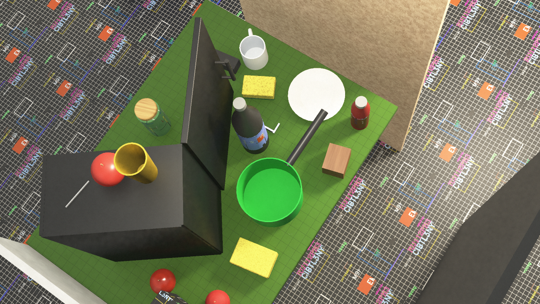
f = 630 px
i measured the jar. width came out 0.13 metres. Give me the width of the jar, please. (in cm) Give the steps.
Physical size ~ 13.0 cm (given)
Answer: 13.0 cm
